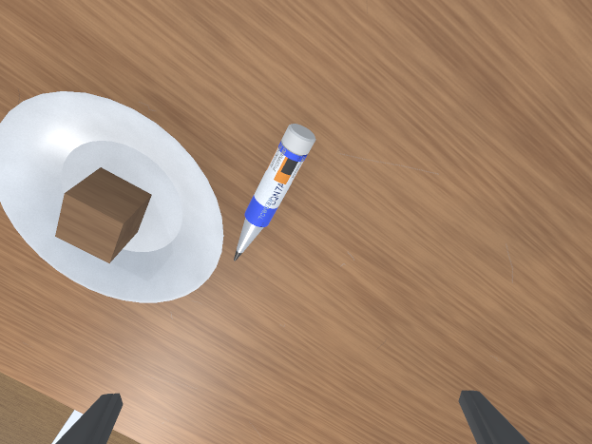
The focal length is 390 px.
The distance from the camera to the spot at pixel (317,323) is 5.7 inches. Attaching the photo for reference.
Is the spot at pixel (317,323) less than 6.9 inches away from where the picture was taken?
Yes.
